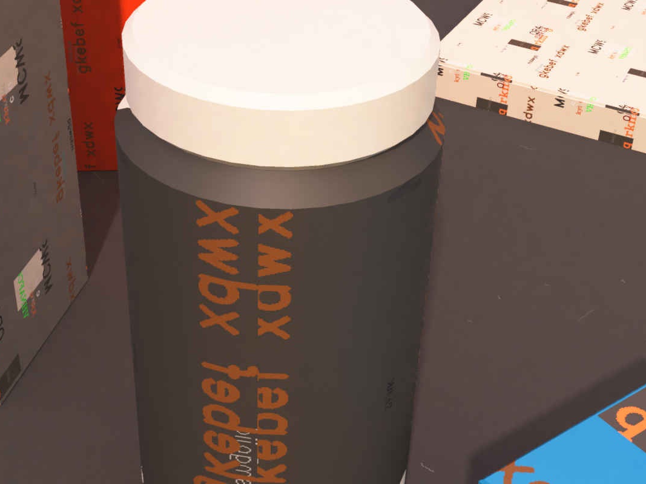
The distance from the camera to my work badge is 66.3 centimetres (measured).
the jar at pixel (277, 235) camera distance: 20.3 centimetres
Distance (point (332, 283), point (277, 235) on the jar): 1.6 centimetres
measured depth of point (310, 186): 20.1 centimetres
